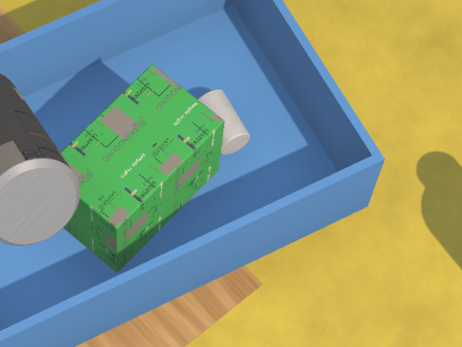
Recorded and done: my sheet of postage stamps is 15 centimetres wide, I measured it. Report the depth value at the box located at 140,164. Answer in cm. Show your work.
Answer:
Physical size ~ 13.0 cm
Endpoints: (69, 232), (198, 100)
Size in the image = sqrt((198 - 69)**2 + (232 - 100)**2) = 185 px
Focal length ~ 1460 px
Distance from the camera = focal length * physical size / size in the image = 1460 * 13.0 / 185 = 102.6 cm
